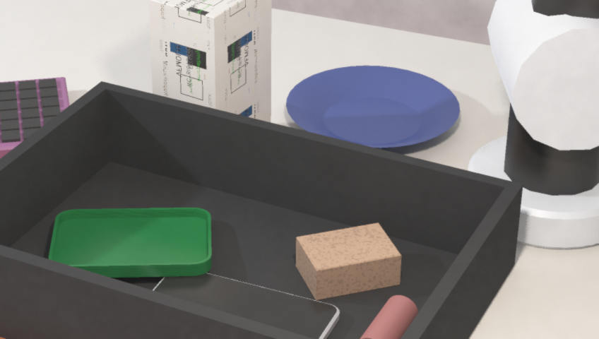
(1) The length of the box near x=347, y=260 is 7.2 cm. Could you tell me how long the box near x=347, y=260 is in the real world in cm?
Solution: 7.2 cm.
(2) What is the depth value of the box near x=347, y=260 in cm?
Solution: 101.1 cm.
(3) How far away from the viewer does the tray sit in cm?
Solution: 106 cm.
